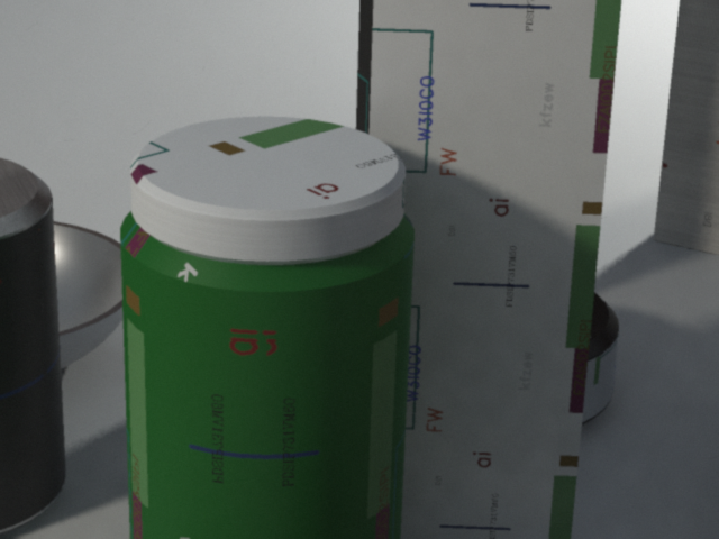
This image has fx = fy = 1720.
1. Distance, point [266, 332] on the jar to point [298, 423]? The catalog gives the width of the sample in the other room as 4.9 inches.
Around 1.1 inches, point to point.
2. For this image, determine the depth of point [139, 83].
38.4 inches from the camera.
